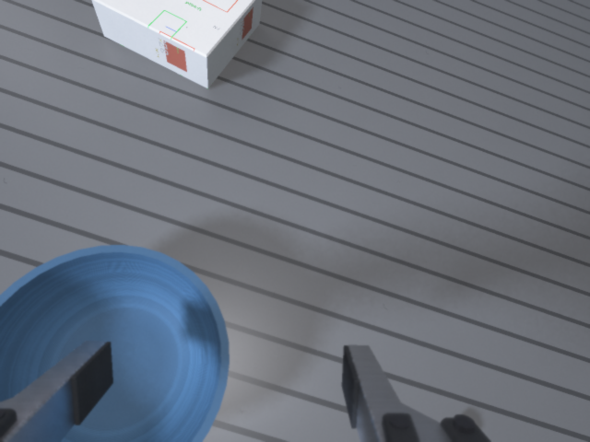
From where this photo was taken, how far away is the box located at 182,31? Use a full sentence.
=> The depth at the box located at 182,31 is 18.7 centimeters.
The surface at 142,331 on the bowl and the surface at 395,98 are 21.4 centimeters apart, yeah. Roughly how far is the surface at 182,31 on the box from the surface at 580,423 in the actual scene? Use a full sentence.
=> Measured point to point, the surface at 182,31 on the box and the surface at 580,423 are 30.3 centimeters apart.
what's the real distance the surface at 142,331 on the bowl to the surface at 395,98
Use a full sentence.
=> A straight line from the surface at 142,331 on the bowl to the surface at 395,98 would be 21.4 centimeters long.
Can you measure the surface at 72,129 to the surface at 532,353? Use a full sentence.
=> The 3D distance between the surface at 72,129 and the surface at 532,353 comes to 28.1 centimeters.
